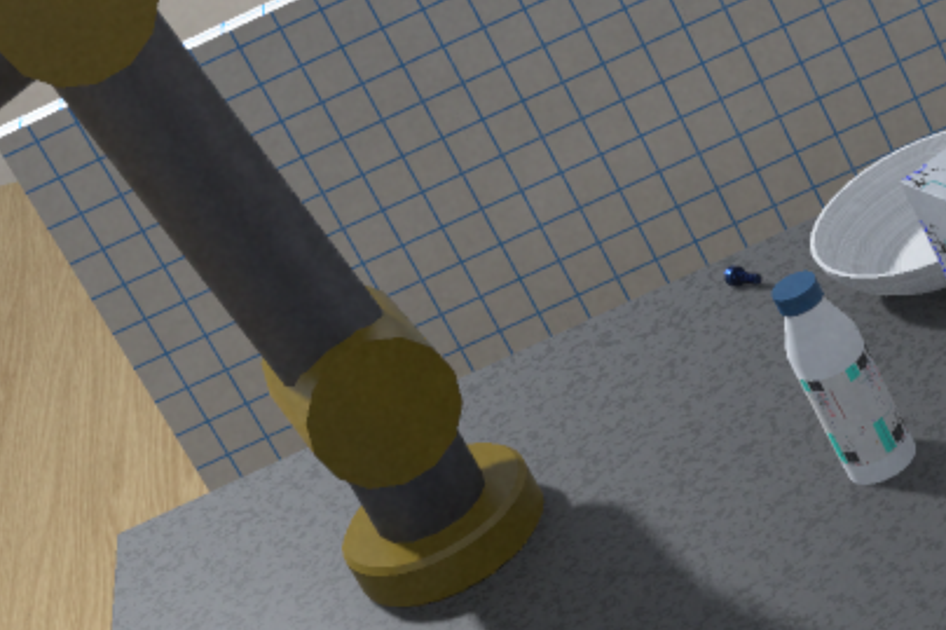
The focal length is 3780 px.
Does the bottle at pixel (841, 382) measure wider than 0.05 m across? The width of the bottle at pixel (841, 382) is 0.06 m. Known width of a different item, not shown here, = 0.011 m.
yes
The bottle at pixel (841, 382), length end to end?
It's 0.19 m long.
